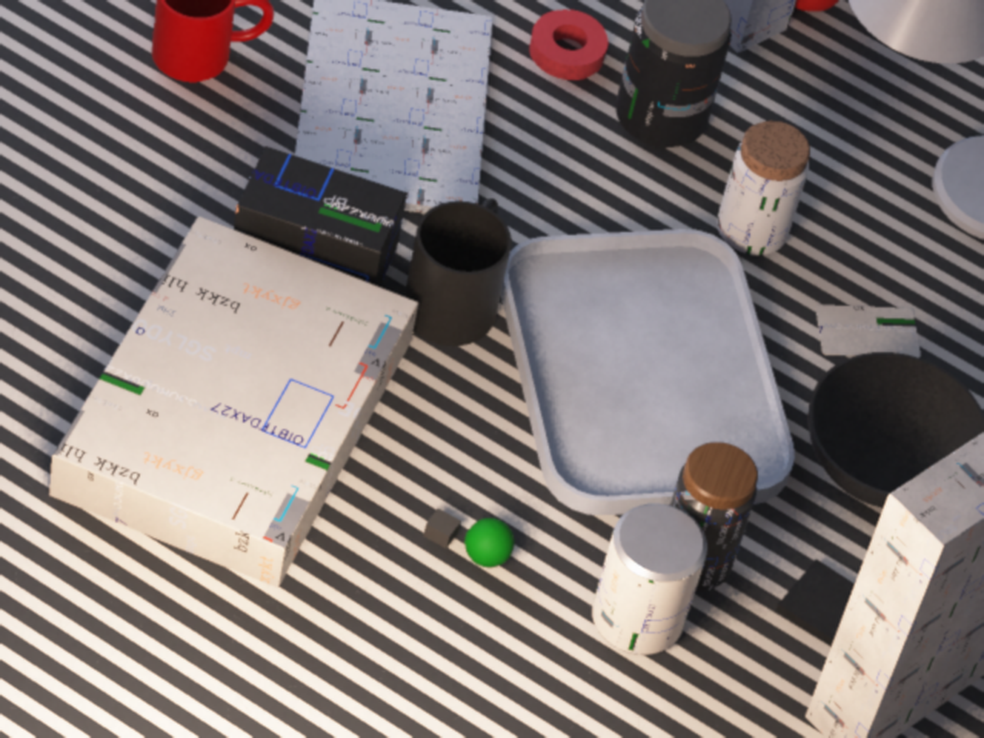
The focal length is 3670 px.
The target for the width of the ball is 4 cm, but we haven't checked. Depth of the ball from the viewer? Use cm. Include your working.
Physical size ~ 3.9 cm
Opposite edges: (465, 542), (514, 542)
Size in pixels = 514 - 465 = 49 px
Distance from the camera = focal length * physical size / size in pixels = 3670 * 3.9 / 49 = 292.1 cm
